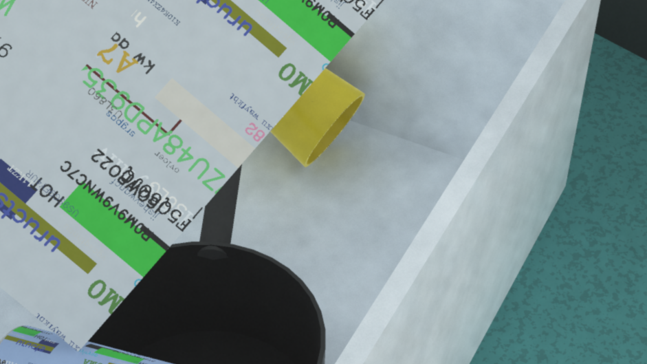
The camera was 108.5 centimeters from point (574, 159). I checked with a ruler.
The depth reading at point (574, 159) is 108.5 centimeters.
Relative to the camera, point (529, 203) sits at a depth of 94 centimeters.
